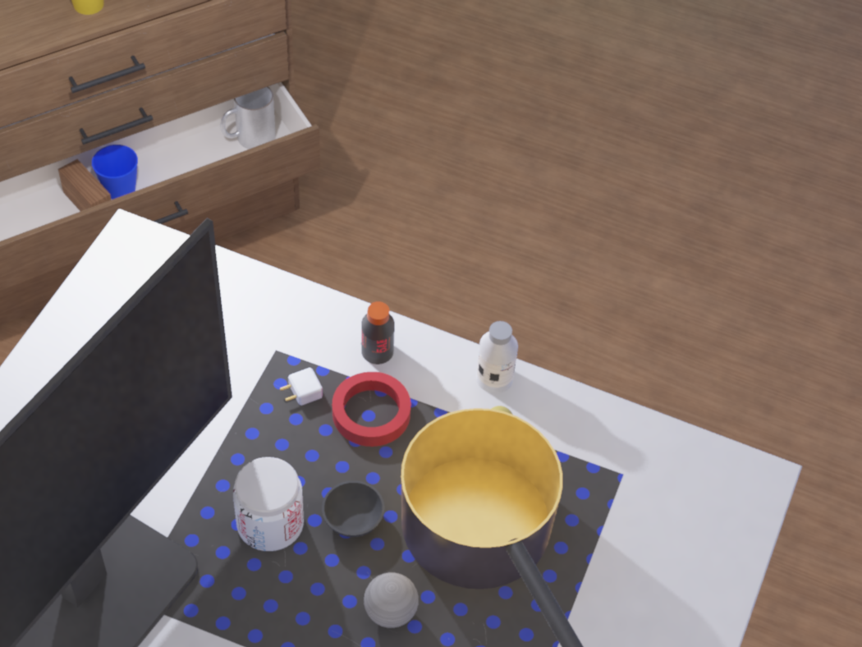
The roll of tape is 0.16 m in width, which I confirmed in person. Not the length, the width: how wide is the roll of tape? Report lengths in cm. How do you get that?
Real size = 16.0 cm (given)
No estimate is needed, so the answer is 16.0 cm.
